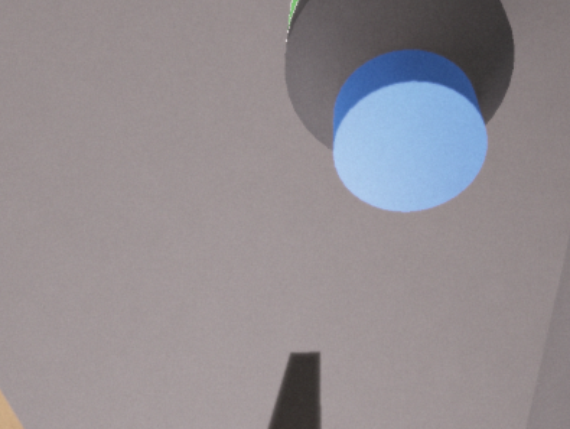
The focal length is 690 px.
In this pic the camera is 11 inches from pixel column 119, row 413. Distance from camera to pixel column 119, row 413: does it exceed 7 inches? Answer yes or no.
yes
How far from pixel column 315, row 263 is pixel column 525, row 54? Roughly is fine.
4 inches
